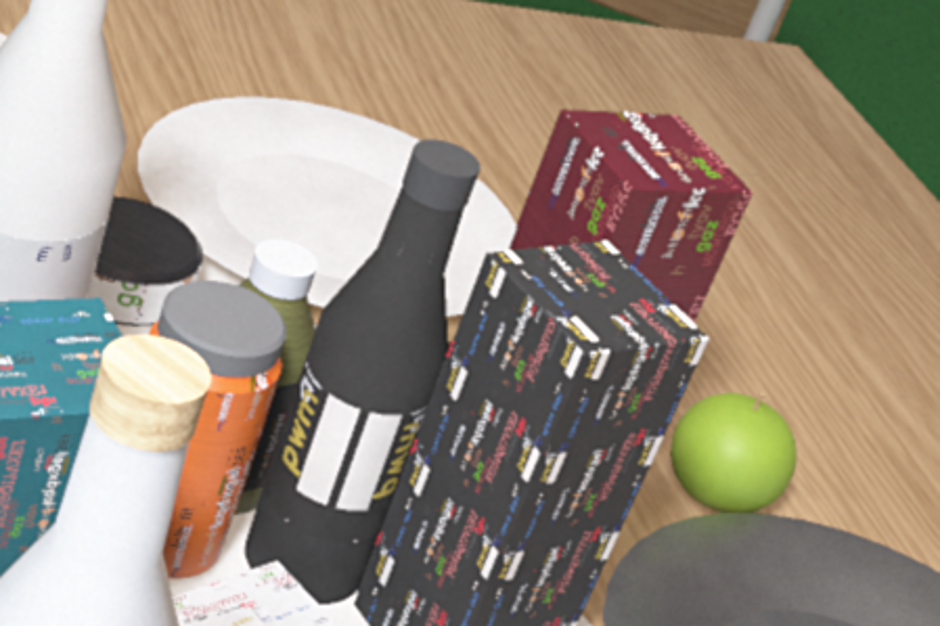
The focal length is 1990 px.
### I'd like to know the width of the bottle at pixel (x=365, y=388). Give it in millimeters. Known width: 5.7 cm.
57 millimeters

